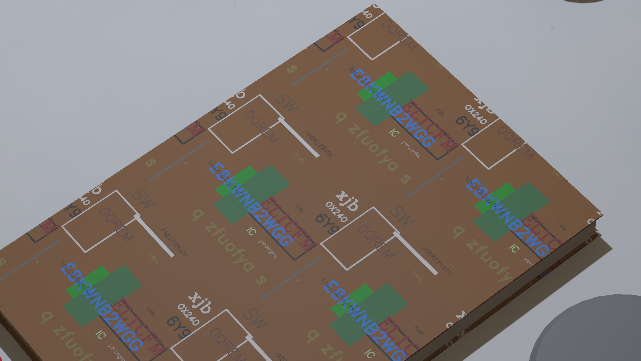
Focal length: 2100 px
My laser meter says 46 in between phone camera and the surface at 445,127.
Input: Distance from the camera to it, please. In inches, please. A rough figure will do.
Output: 46 in.
